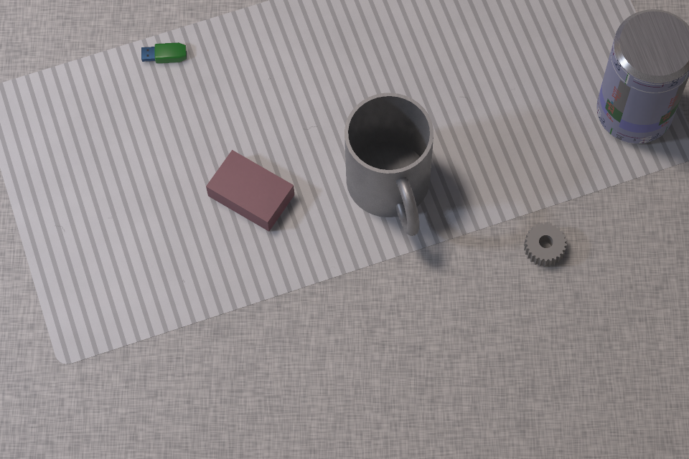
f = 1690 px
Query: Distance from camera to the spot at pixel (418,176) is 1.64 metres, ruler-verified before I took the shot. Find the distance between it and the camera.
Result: 1.64 metres.
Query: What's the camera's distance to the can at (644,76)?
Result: 1.6 metres.
